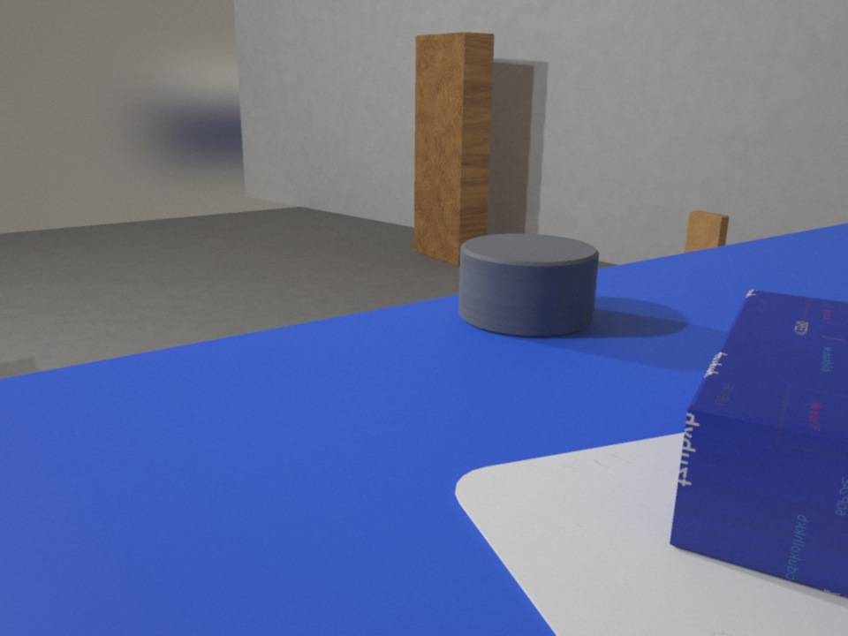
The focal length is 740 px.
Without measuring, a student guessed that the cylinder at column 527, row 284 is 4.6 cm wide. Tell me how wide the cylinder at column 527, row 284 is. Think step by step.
Distance from the camera ≈ 24.1 cm
Edge pixels: (459, 282), (595, 288)
Apparent size = sqrt((595 - 459)^2 + (288 - 282)^2) = 136 px
Real size = distance from the camera * apparent size / focal length = 24.1 * 136 / 740 = 4.4 cm
